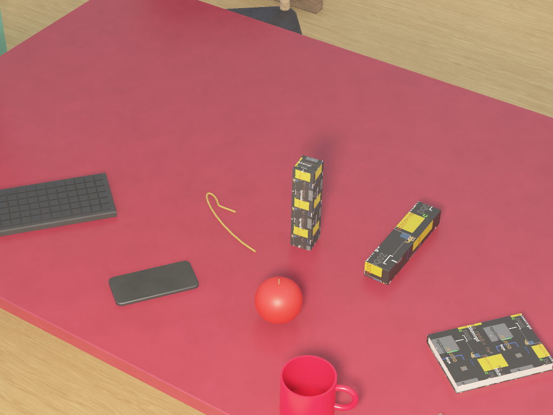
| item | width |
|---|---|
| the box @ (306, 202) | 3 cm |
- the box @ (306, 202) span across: 3 cm
